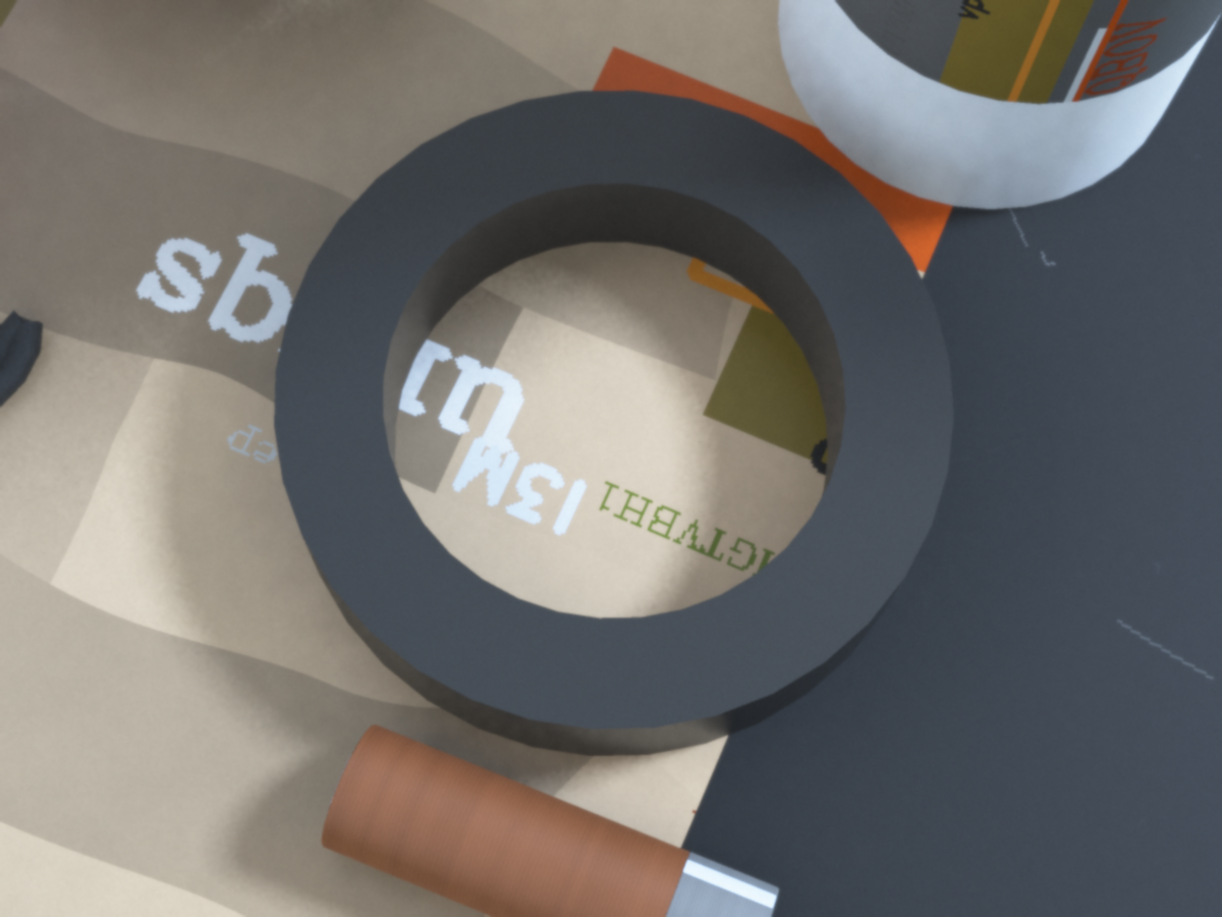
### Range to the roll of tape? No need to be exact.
Roughly 0.35m.

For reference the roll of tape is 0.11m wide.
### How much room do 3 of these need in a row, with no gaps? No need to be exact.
0.33m.

